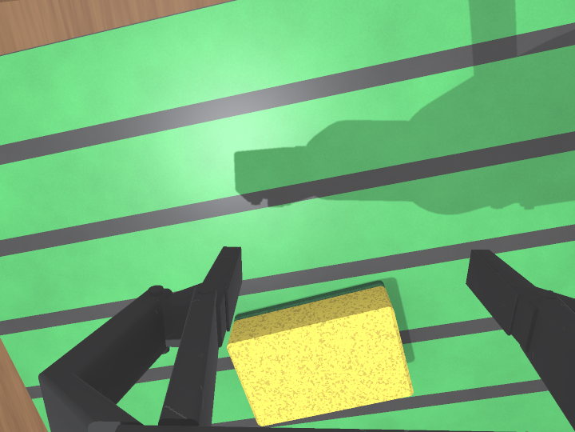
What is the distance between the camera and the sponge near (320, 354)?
roughly 9.1 inches

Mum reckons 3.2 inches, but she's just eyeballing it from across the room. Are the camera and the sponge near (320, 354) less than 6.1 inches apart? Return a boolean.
false

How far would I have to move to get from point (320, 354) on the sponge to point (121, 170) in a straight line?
roughly 6 inches

